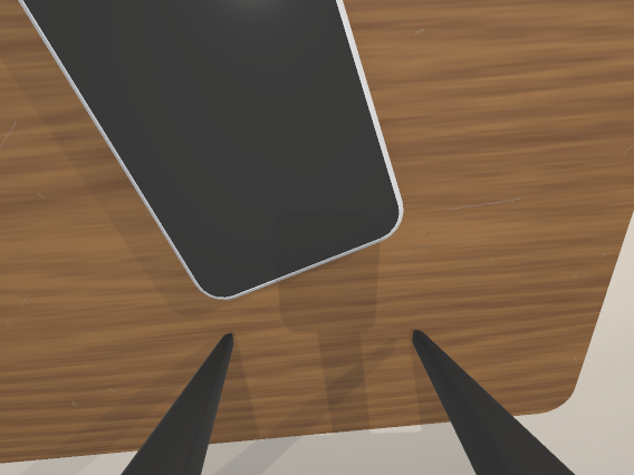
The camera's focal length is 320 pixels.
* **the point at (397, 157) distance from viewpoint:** 10.5 cm
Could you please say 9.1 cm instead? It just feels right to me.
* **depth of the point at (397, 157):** 10.5 cm
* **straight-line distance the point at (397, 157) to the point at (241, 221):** 5.5 cm
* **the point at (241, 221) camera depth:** 9.9 cm
